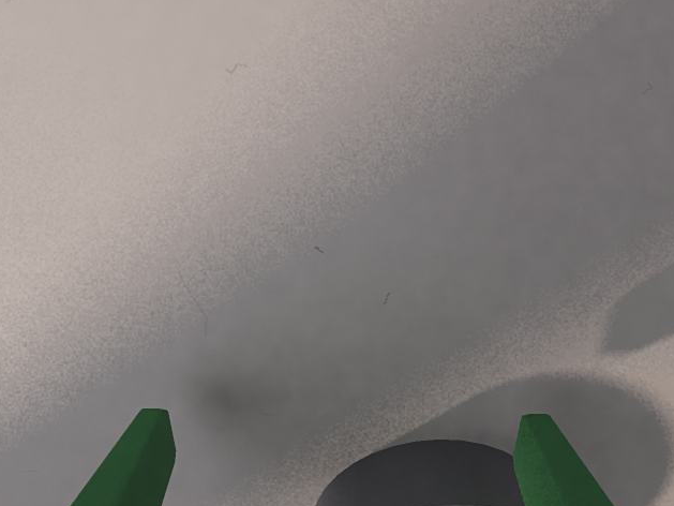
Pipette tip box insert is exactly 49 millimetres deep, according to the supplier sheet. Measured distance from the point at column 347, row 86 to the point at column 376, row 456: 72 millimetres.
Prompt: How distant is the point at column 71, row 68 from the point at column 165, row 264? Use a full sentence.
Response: The vector from the point at column 165, row 264 to the point at column 71, row 68 has a length of 32 millimetres.

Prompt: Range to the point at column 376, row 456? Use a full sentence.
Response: The z-distance from the camera to the point at column 376, row 456 is 108 millimetres.

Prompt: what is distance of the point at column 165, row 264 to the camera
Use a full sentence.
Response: In camera coordinates, the point at column 165, row 264 has a depth of 89 millimetres.

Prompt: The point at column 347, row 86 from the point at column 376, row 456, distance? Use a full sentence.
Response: The distance from the point at column 347, row 86 to the point at column 376, row 456 is 72 millimetres.

